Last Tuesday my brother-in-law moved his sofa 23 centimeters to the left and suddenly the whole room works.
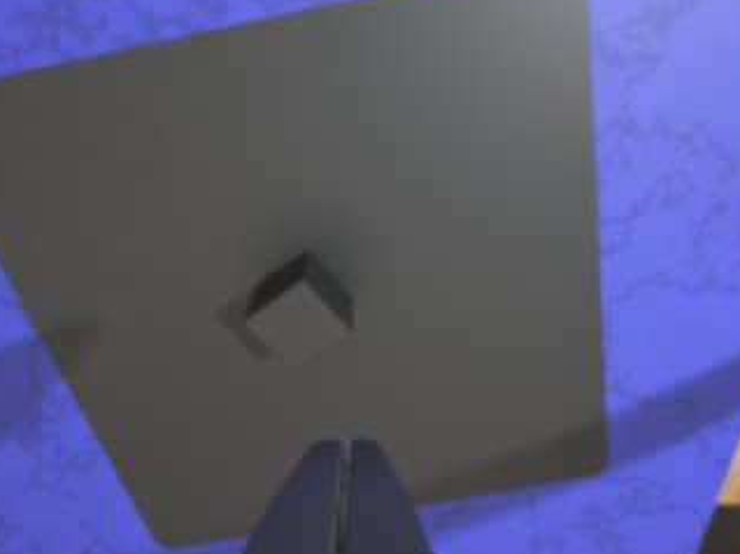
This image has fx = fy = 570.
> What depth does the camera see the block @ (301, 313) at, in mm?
Its depth is about 352 millimetres.
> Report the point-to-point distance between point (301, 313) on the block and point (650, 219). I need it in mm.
I get 239 millimetres.
